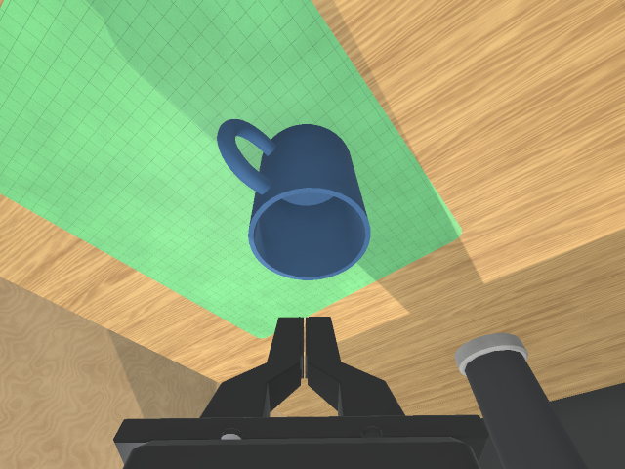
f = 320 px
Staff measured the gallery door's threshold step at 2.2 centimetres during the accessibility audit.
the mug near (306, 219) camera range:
25.5 centimetres
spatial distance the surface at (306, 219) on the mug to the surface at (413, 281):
15.9 centimetres
